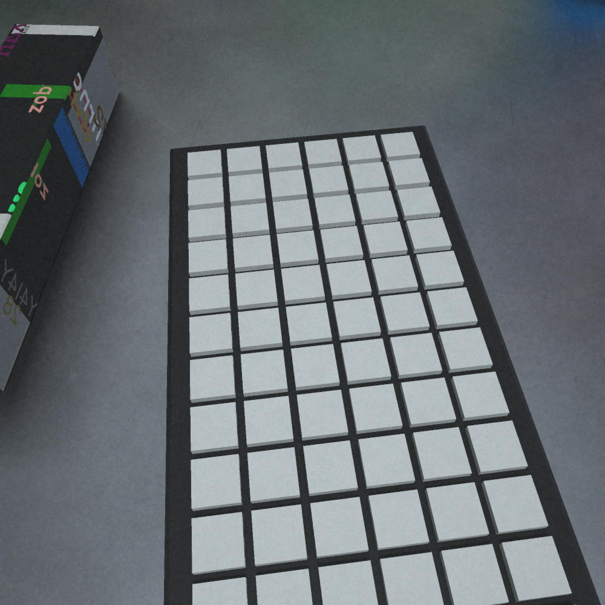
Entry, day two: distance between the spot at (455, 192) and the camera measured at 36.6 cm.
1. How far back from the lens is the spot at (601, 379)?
29.1 cm.
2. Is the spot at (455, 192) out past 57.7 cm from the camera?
No.
